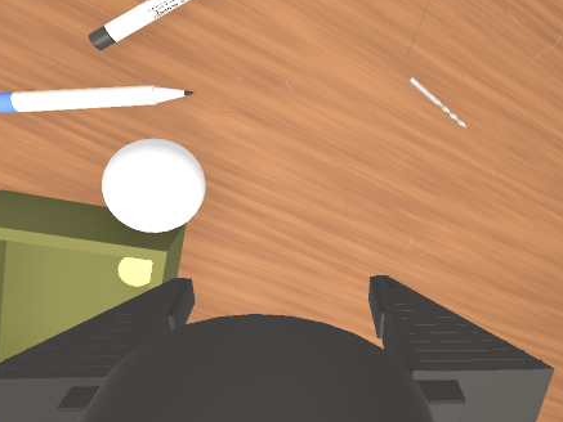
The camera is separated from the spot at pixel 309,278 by 11.5 inches.
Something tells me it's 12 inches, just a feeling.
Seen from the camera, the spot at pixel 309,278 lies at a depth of 11.5 inches.
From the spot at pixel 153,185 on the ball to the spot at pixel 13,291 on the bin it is 6.1 inches.
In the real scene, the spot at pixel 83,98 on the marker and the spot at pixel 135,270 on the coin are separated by 4.9 inches, point to point.
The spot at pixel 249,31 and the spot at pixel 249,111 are 2.1 inches apart.
